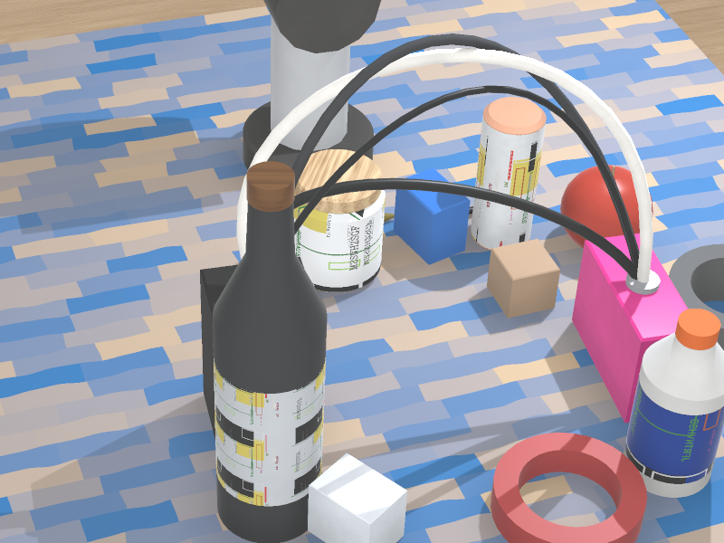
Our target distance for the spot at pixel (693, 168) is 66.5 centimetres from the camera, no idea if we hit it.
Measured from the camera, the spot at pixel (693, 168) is 155.4 centimetres away.
